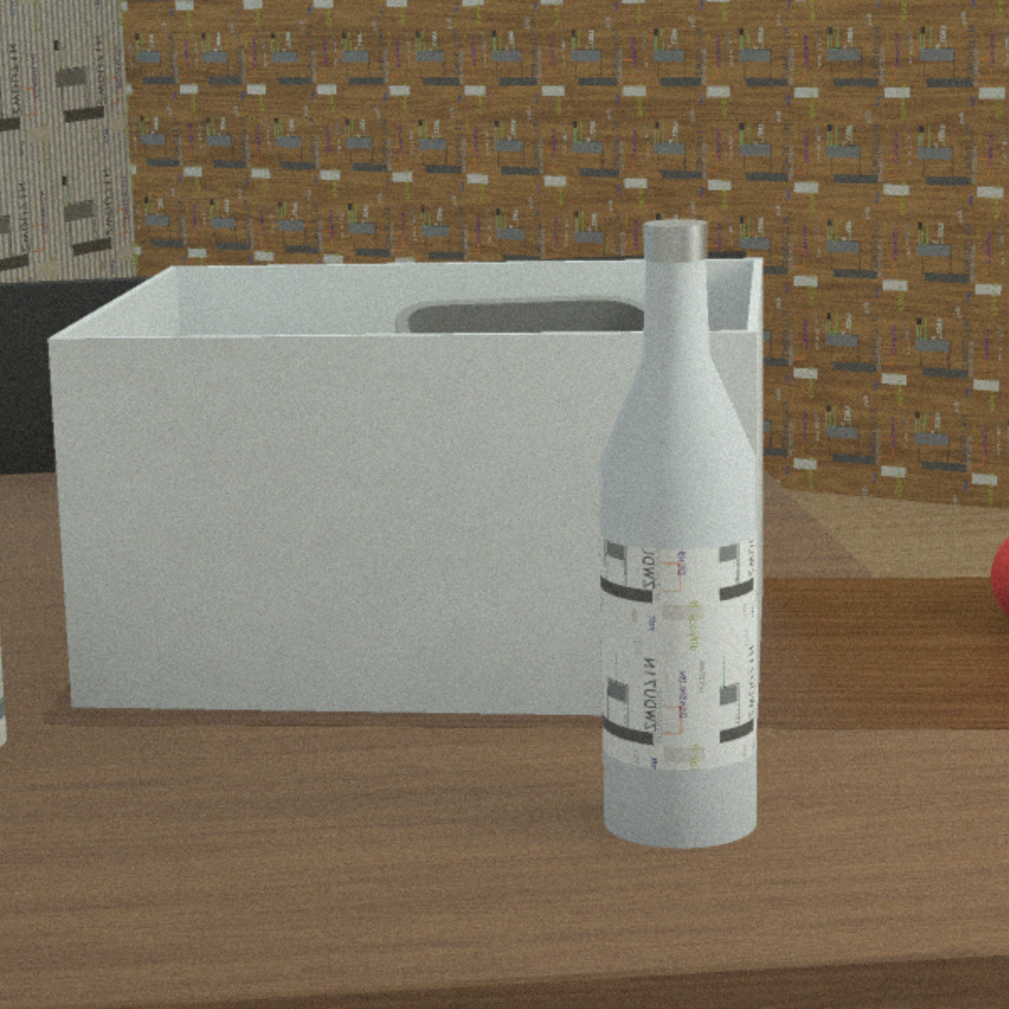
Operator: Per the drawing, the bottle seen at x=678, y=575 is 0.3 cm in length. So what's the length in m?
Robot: I think there's been a mix-up: it looks like 0.3 metres, not 0.3 cm.
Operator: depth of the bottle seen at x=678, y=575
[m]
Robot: 1.21 metres.
